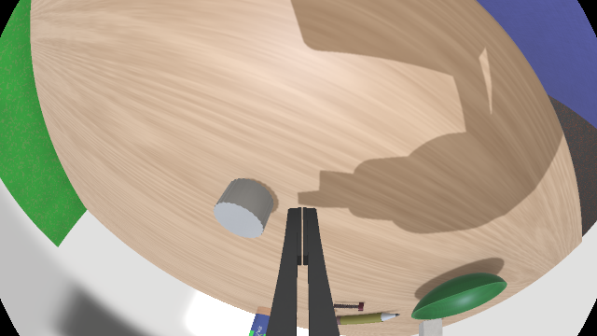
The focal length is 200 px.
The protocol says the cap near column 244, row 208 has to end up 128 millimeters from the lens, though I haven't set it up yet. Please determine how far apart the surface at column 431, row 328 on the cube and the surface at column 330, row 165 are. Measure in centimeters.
40.1
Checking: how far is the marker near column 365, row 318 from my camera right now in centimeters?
22.3
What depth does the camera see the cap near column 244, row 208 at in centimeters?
9.5
